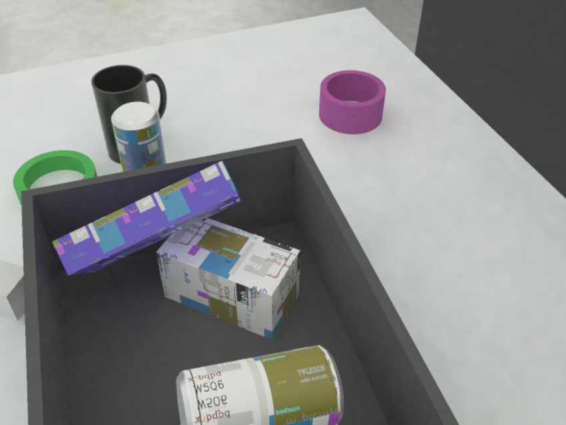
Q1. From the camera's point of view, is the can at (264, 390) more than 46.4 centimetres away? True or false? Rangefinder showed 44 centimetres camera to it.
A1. false

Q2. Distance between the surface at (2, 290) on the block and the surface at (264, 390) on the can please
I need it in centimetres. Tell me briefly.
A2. 30.1 centimetres

